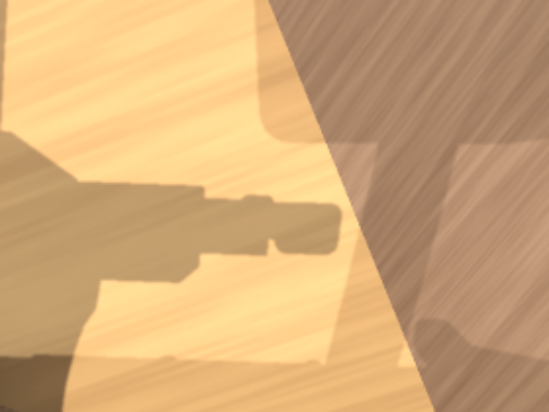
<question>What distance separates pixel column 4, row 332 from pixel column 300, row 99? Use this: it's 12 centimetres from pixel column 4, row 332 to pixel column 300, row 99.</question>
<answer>12 centimetres</answer>
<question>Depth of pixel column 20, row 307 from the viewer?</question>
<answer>31.3 centimetres</answer>
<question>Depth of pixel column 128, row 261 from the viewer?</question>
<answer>30.8 centimetres</answer>
